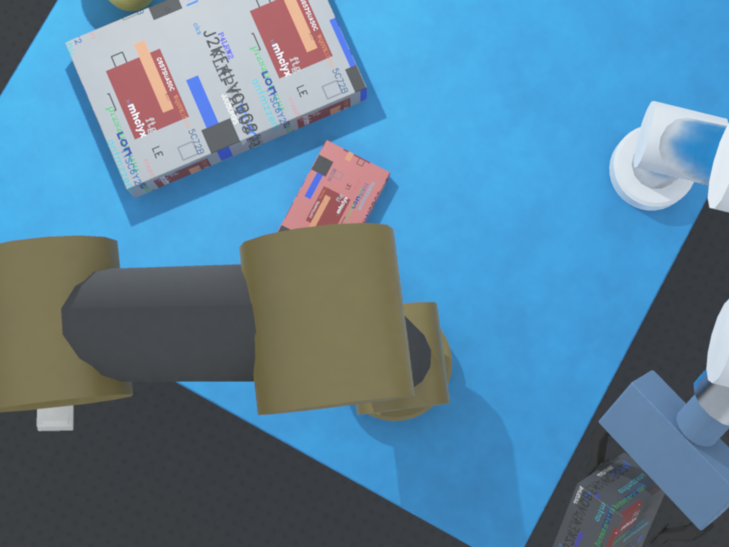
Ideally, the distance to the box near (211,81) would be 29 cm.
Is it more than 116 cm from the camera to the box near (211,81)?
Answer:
Yes
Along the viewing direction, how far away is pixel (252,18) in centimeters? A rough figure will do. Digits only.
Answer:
155
